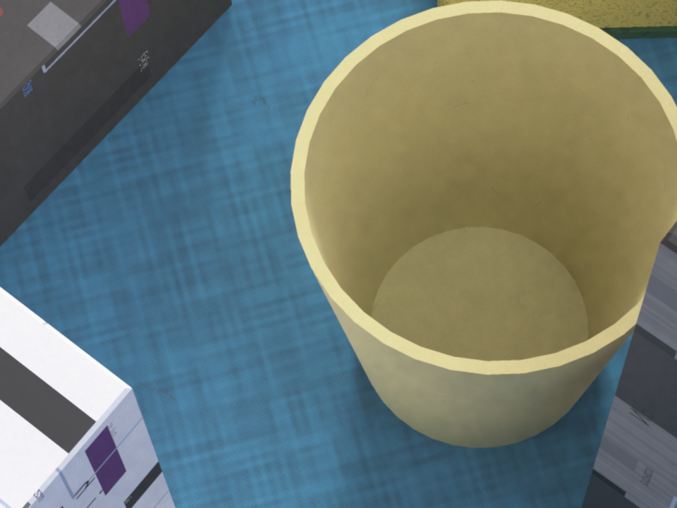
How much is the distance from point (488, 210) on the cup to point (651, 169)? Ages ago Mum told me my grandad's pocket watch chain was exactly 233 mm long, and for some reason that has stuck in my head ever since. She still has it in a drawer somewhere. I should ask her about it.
77 mm.
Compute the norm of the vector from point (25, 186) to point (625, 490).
189 mm.
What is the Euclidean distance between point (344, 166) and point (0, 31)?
94 mm.
